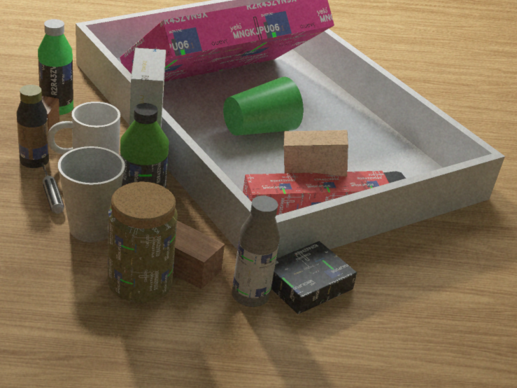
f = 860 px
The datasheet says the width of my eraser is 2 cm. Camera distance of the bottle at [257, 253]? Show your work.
Physical size ≈ 4.6 cm
Opposite edges: (238, 248), (276, 254)
Apparent size = √((276 - 238)² + (254 - 248)²) = 38 px
Distance from the camera = focal length × physical size / apparent size = 860 × 4.6 / 38 = 104.1 cm
